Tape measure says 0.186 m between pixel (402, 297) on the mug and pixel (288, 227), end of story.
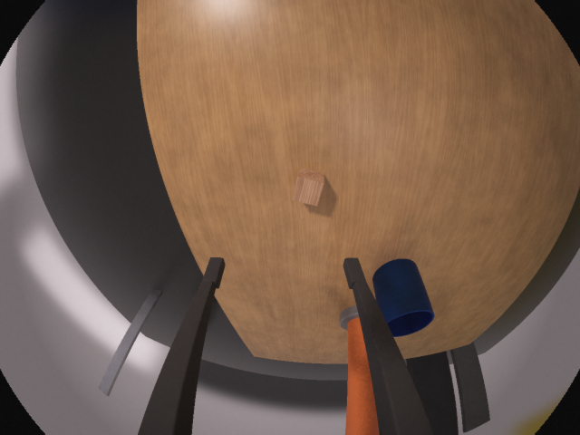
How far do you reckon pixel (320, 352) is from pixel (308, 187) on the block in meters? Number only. 0.568
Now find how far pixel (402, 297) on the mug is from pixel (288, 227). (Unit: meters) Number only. 0.186
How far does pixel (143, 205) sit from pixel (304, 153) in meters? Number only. 1.458
